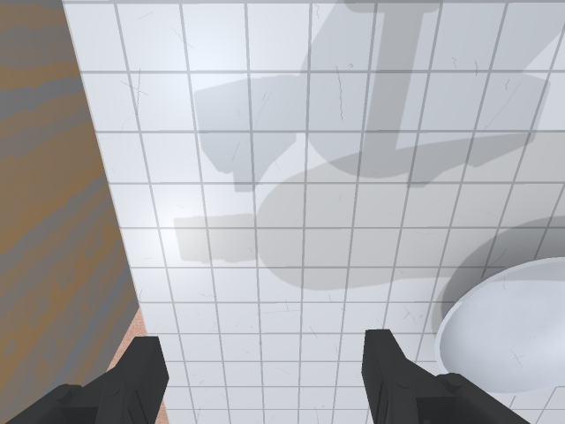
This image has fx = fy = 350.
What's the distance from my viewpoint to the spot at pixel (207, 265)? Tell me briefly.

Its depth is about 203mm.

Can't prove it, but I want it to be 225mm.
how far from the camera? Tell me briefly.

It's about 203mm away.

